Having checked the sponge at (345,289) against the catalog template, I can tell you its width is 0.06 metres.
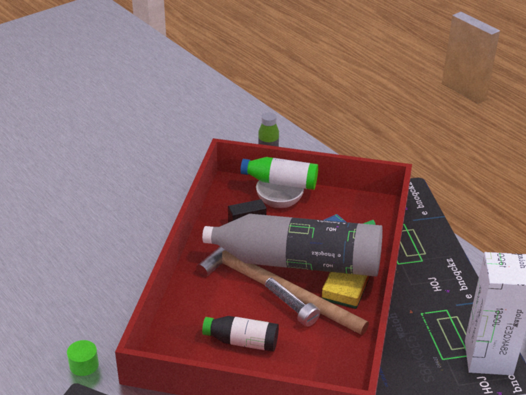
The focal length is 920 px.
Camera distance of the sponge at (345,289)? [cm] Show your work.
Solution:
Real size = 6.0 cm (as stated)
Edge pixels: (325, 282), (363, 292)
Size in pixels = √((363 - 325)² + (292 - 282)²) = 39 px
Depth = focal length · real size / size in pixels = 920 · 6.0 / 39 = 141.5 cm
